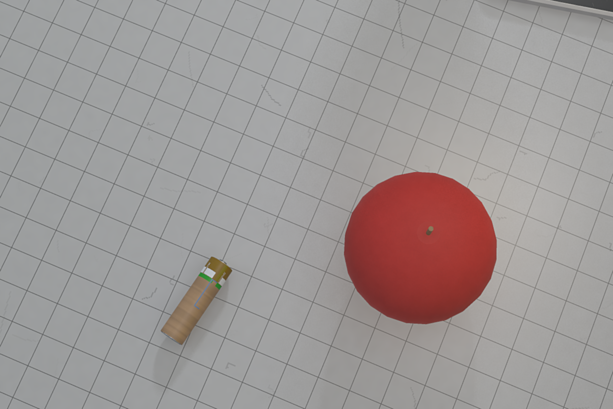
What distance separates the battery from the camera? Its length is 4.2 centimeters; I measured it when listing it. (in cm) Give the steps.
Real size ≈ 4.2 cm (your figure)
Edge pixels: (170, 338), (223, 261)
Apparent size = √((223 − 170)² + (338 − 261)²) = 93 px
Focal length ≈ 1160 px
Depth = focal length × real size / apparent size = 1160 × 4.2 / 93 = 52.4 cm
